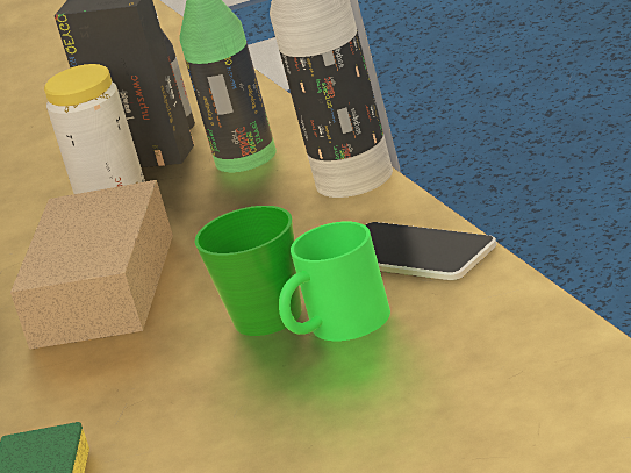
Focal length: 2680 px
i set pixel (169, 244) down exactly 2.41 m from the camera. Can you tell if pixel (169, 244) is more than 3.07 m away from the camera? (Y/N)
N.
